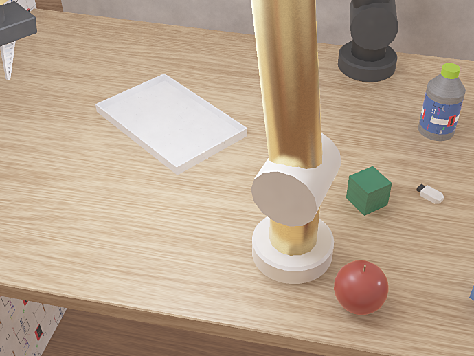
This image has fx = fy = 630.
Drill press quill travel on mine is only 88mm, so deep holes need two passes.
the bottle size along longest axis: 139mm
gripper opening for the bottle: 63mm
